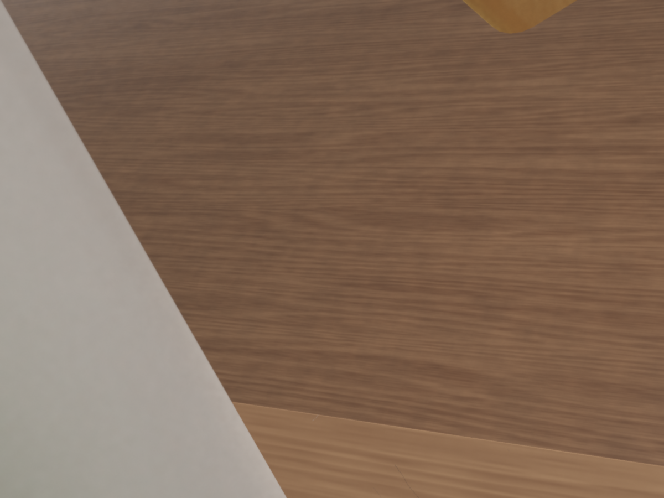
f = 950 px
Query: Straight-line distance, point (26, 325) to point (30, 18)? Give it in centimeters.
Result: 381 centimetres.
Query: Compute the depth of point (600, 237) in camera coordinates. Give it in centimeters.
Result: 187 centimetres.
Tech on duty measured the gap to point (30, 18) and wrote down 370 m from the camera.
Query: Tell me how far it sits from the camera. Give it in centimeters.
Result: It looks closer to 367 centimetres, so I'd double-check that 370 m.
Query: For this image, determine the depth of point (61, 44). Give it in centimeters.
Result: 339 centimetres.
